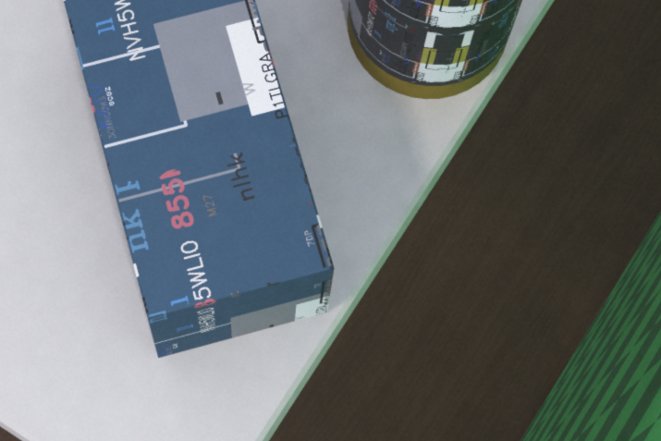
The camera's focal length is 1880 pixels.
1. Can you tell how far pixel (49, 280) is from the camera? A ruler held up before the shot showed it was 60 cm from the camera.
60 cm.
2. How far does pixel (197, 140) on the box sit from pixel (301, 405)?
84.8 cm.
